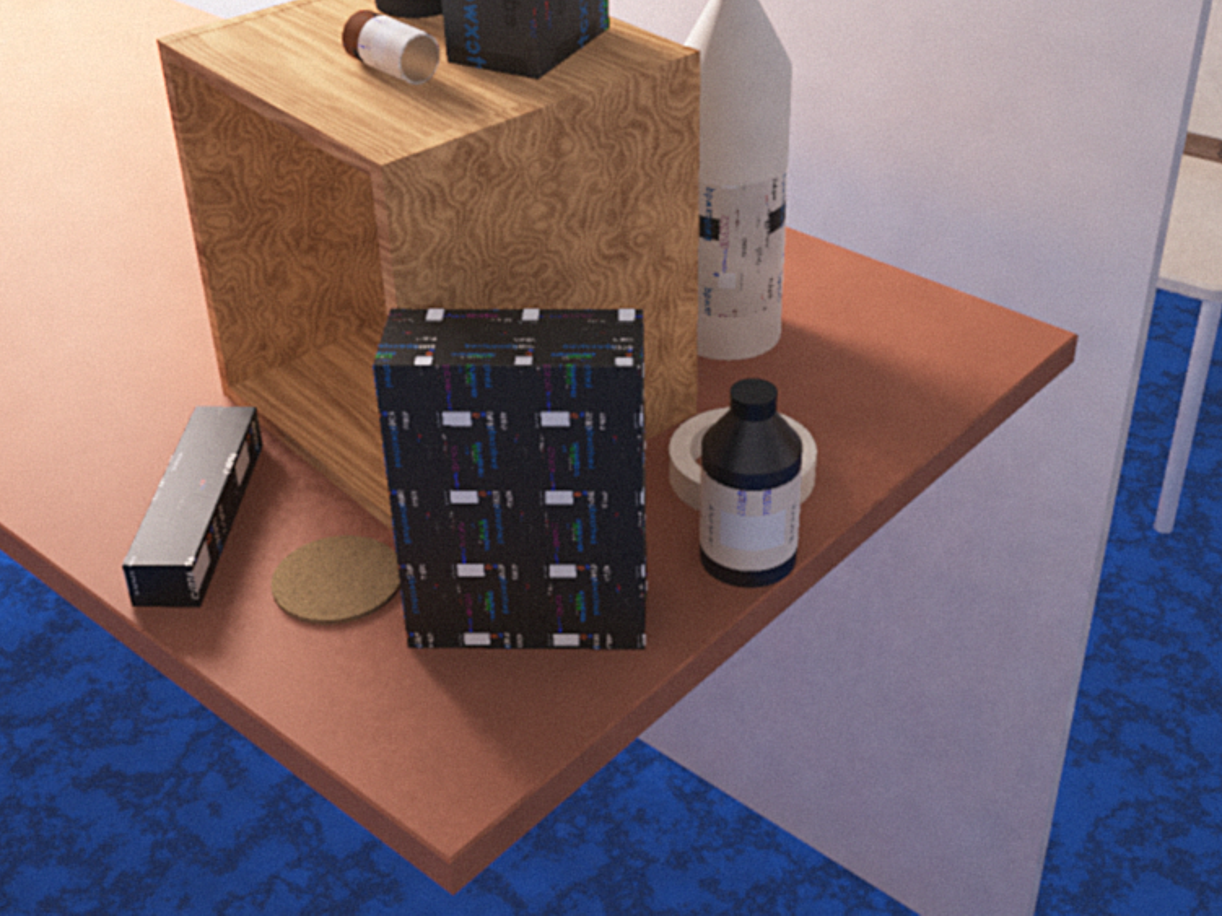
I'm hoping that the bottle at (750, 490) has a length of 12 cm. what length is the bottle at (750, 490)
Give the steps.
Distance from the camera ≈ 102.0 cm
Endpoints: (747, 586), (754, 378)
Span in pixels = sqrt((754 - 747)^2 + (586 - 378)^2) = 208 px
Focal length ≈ 1590 px
Actual span = distance from the camera * span in pixels / focal length = 102.0 * 208 / 1590 = 13.3 cm
